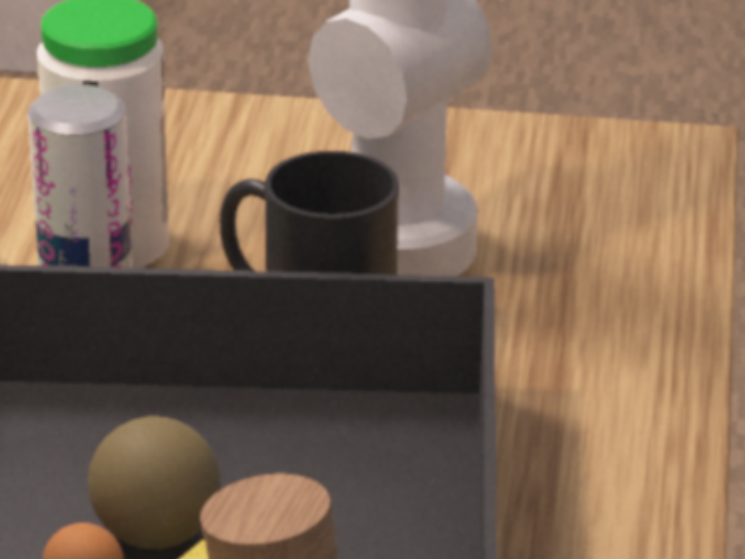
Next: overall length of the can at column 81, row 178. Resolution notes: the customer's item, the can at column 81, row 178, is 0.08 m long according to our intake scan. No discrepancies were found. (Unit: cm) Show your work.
True size = 8.0 cm (from the question)
There's nothing to calculate: the length is 8.0 cm.
